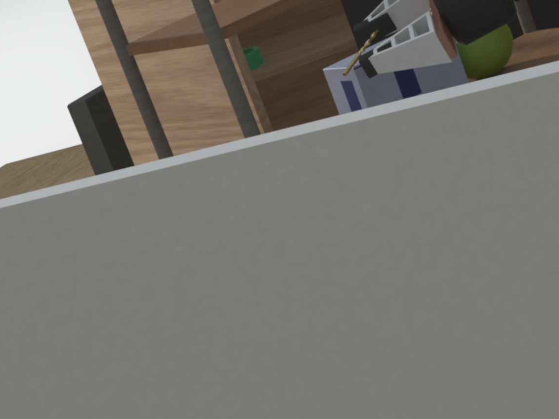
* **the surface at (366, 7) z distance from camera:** 81.9 in.
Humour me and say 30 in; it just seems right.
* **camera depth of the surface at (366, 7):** 81.9 in.
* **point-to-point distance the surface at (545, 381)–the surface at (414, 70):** 37.3 in.
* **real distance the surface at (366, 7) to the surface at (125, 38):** 20.7 in.
